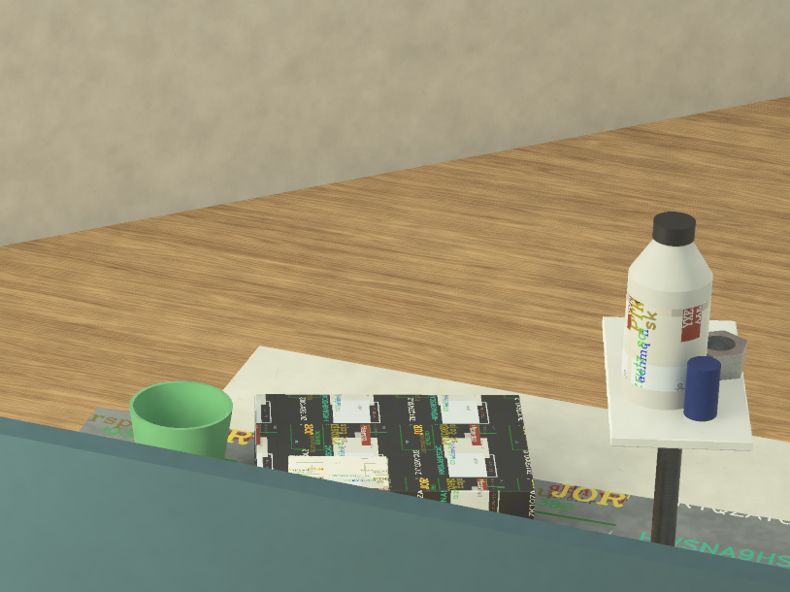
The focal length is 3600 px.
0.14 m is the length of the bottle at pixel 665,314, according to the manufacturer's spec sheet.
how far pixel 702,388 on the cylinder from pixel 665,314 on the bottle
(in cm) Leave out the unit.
6
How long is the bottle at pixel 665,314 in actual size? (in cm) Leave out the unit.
14
